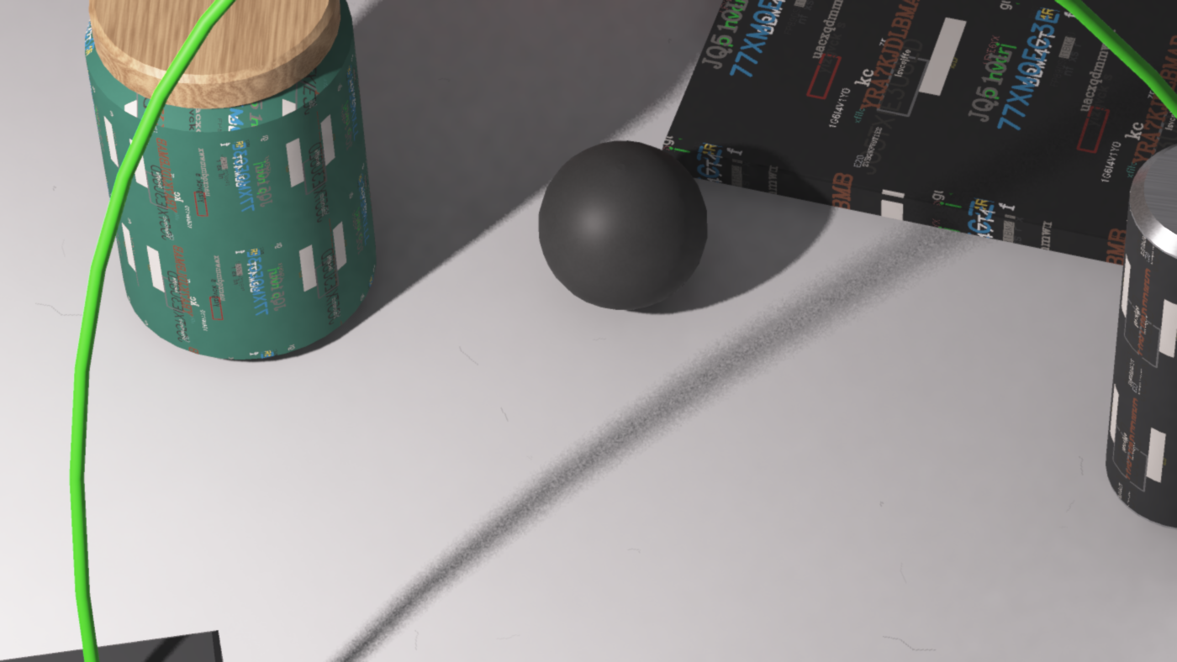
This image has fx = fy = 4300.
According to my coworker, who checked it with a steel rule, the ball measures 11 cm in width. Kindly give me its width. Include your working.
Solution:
Actual span = 11.0 cm (given)
So the width is 11.0 cm.
